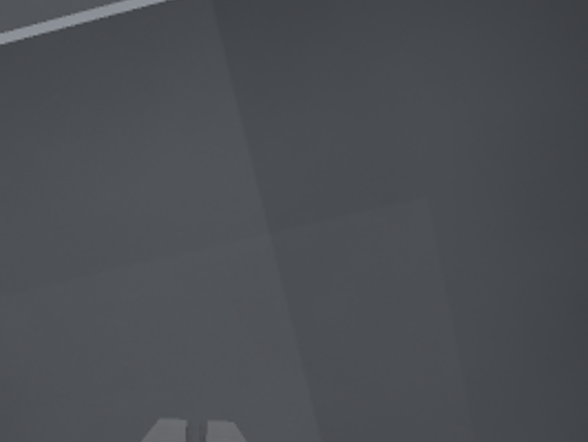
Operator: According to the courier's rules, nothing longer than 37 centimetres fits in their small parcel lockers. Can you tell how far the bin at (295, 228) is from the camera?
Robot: Roughly 16.1 centimetres.
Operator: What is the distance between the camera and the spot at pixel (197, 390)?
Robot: Roughly 17.1 centimetres.
